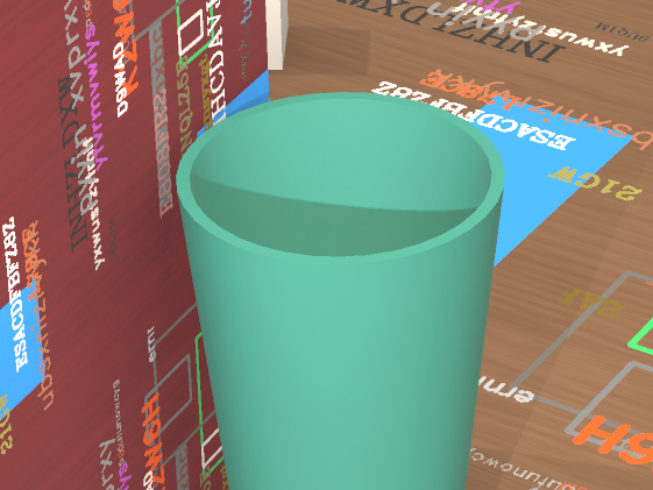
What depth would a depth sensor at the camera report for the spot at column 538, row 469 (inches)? It's 29.5 in away.
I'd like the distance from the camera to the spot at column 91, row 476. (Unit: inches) Estimated at 26.3 in.
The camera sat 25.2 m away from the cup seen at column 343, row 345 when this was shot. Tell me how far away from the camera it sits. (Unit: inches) That 25.2 m doesn't fit this picture. I'd estimate 25.2 in.
